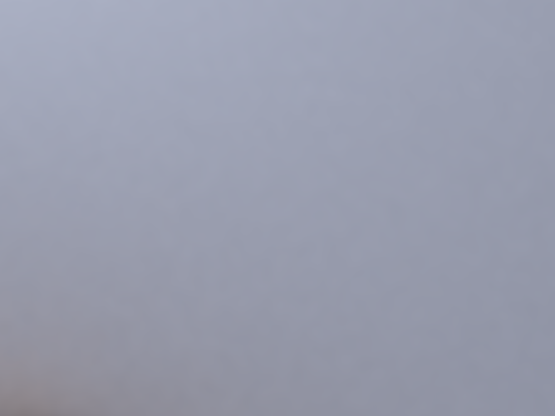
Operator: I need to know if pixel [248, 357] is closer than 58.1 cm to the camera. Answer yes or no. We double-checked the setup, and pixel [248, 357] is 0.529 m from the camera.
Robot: yes
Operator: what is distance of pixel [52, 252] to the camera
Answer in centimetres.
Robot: roughly 54.7 cm
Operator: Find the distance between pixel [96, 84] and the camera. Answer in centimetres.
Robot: roughly 48.4 cm
